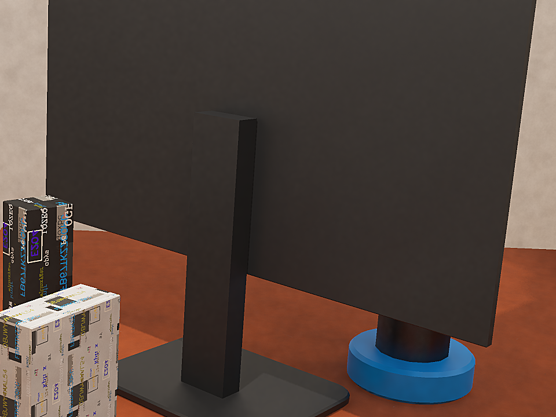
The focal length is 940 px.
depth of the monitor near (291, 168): 84.6 centimeters
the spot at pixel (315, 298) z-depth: 124.9 centimeters
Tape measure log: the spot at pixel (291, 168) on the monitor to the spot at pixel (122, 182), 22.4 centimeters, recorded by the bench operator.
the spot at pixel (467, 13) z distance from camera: 72.1 centimeters
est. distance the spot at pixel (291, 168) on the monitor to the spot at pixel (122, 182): 22.4 centimeters
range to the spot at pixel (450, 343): 102.1 centimeters
